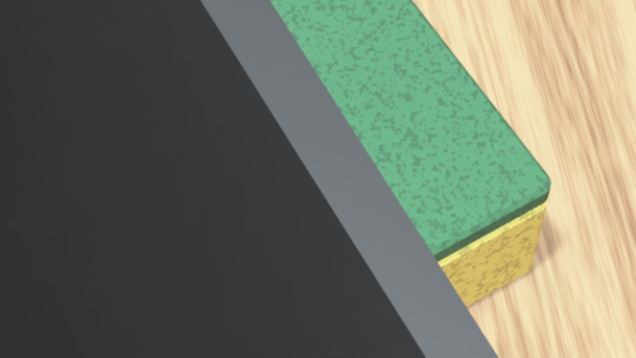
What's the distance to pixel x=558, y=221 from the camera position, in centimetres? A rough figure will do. About 86 cm from the camera.
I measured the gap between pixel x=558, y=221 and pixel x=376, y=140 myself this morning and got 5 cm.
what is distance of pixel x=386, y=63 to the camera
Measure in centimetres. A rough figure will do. 79 cm from the camera.
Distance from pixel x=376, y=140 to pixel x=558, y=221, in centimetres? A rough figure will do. No need to estimate: it's 5 cm.
